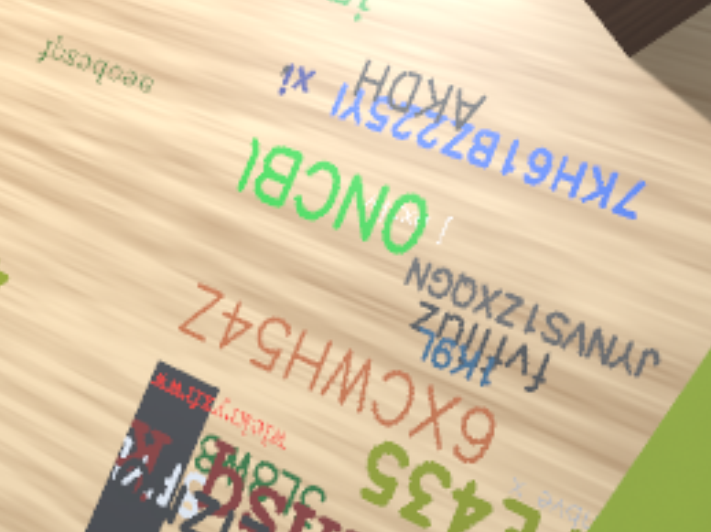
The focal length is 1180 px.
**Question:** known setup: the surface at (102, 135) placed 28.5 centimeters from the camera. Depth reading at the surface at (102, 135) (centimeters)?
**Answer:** That's given as 28.5 centimeters.

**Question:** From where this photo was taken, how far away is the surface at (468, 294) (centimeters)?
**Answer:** 23.3 centimeters.

